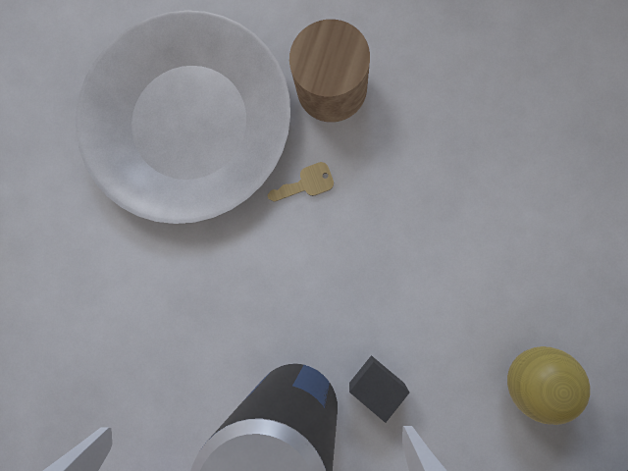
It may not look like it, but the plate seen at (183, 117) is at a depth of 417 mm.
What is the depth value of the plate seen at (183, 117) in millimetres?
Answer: 417 mm.
